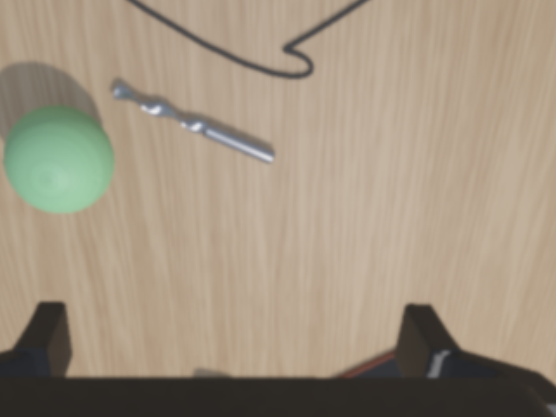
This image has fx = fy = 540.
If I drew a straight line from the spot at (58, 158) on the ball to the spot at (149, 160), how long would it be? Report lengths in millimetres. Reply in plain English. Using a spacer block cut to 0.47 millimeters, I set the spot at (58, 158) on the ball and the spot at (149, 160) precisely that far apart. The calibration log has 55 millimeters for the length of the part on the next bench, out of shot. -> It looks closer to 89 millimeters, so I'd double-check that 0.47 millimeters.
